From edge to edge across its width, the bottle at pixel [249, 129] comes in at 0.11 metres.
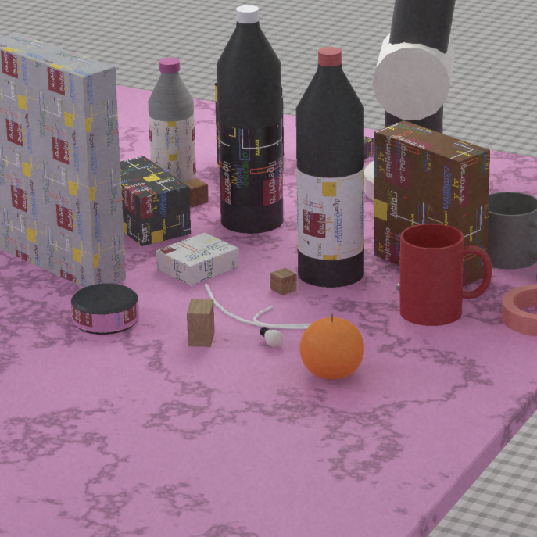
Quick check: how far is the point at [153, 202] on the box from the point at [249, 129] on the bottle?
Approximately 0.21 metres
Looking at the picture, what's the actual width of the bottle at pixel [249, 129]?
0.11 metres
